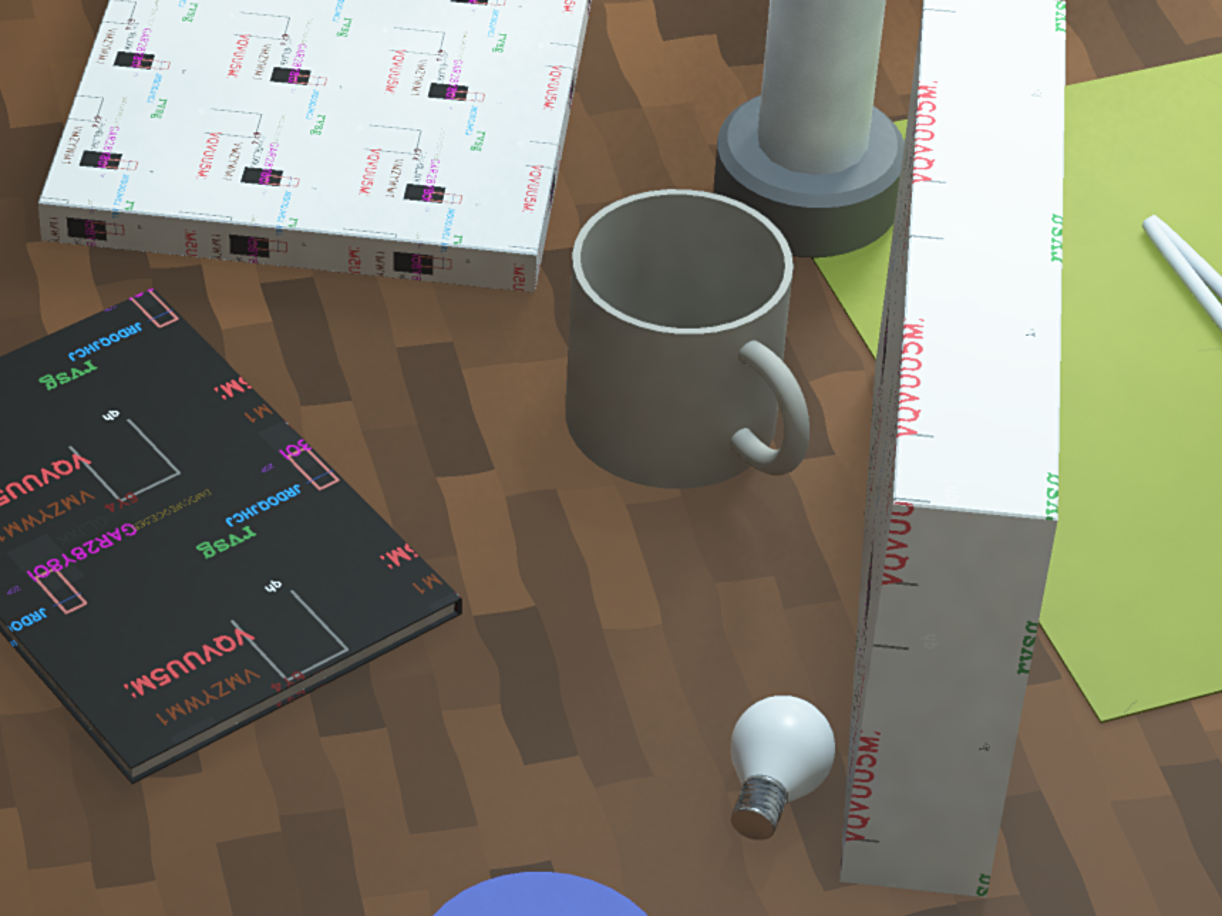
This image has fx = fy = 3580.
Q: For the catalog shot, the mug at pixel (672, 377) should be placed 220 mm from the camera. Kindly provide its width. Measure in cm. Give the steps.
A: Distance from the camera: about 139.4 cm
Opposite edges: (568, 350), (786, 327)
Span in pixels = sqrt((786 - 568)^2 + (350 - 327)^2) = 219 px
Physical span = distance from the camera * span in pixels / focal length = 139.4 * 219 / 3580 = 8.5 cm
